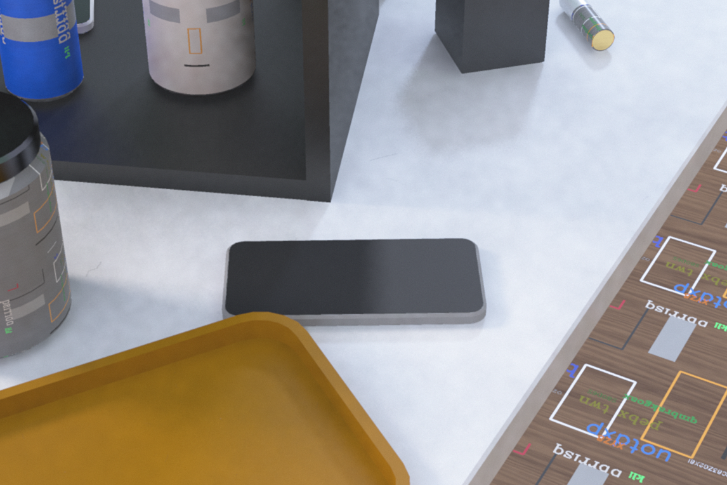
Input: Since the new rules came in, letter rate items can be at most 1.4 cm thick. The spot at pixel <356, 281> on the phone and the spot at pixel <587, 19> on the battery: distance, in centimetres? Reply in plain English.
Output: Roughly 34 centimetres in a straight line.
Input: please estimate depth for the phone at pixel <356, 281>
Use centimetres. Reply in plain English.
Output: 86.2 centimetres.
